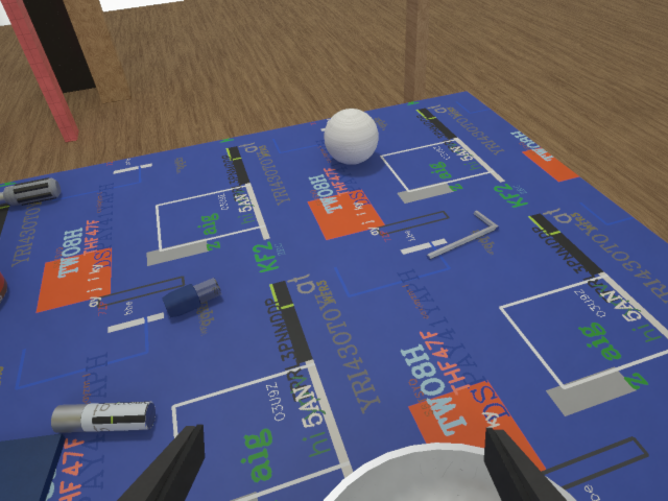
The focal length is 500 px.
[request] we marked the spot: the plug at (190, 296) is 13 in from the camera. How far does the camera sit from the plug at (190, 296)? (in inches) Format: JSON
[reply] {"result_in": 13}
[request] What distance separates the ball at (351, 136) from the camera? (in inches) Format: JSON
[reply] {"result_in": 17}
